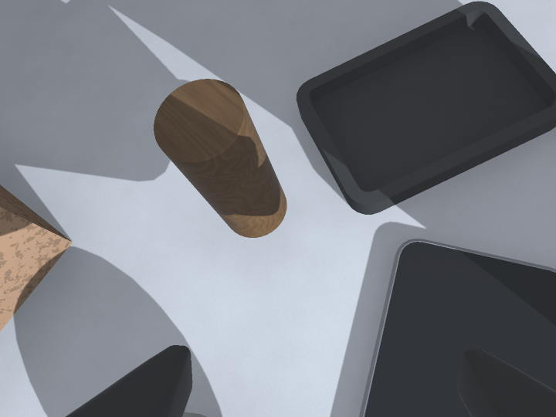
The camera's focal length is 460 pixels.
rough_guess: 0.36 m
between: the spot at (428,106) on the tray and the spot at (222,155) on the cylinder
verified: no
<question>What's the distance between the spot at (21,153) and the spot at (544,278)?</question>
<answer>0.276 m</answer>
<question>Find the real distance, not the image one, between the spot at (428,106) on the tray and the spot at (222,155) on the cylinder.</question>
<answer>0.127 m</answer>
